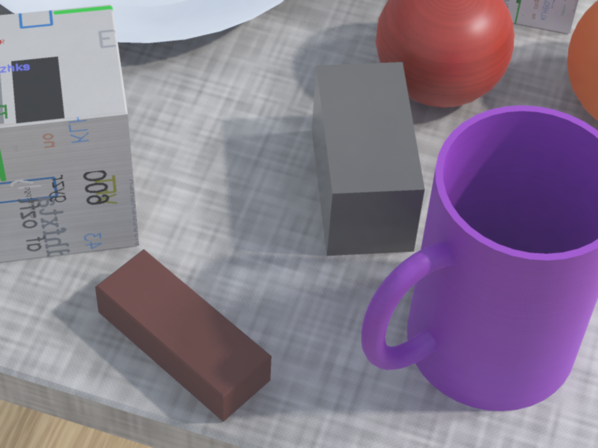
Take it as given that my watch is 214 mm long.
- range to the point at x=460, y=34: 687 mm.
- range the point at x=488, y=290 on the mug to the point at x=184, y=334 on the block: 138 mm.
